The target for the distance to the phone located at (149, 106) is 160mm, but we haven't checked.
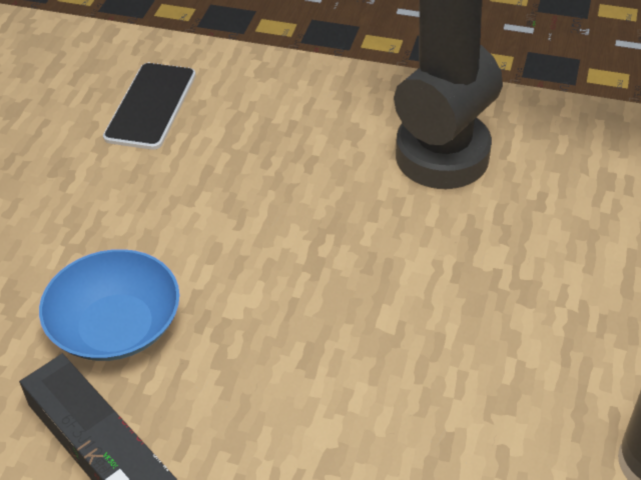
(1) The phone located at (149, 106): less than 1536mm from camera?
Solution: yes
